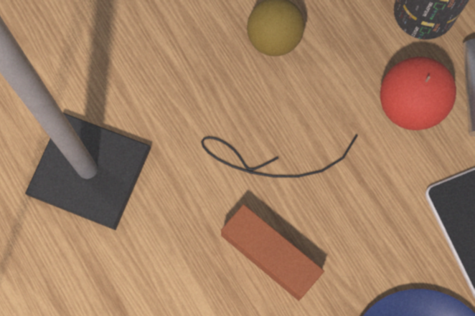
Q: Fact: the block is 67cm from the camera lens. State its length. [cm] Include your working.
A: Depth: about 67.0 cm (given)
Edge pixels: (231, 218), (312, 286)
Size in pixels = sqrt((312 - 231)^2 + (286 - 218)^2) = 106 px
Focal length: about 740 px
True size = depth * size in pixels / focal length = 67.0 * 106 / 740 = 9.6 cm
